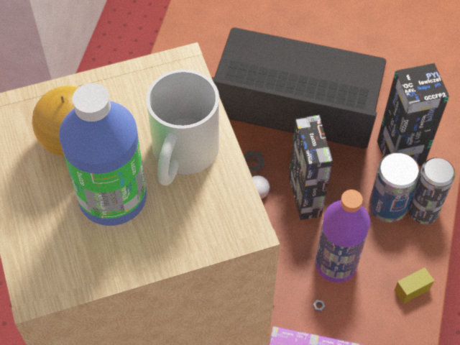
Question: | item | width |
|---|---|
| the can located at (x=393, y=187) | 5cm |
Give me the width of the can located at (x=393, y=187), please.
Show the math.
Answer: Real size ≈ 5.0 cm, as given
So the width is 5.0 cm.
